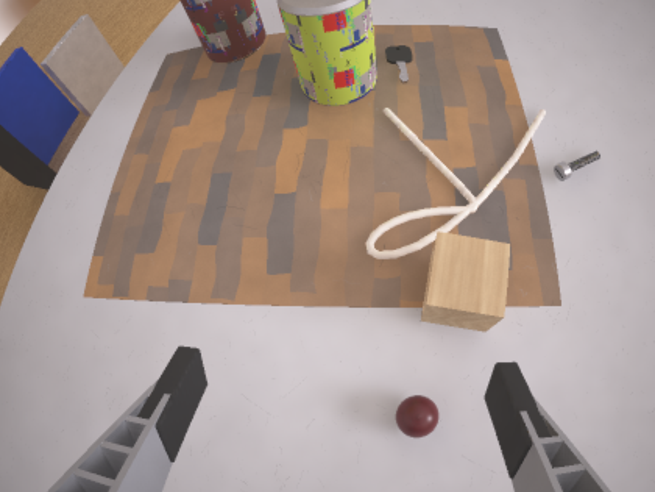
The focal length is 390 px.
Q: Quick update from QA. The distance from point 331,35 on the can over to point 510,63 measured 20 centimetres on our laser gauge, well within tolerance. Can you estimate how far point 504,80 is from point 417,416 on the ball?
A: ~31.1 centimetres.
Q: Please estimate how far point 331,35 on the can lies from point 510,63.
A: 20 centimetres.
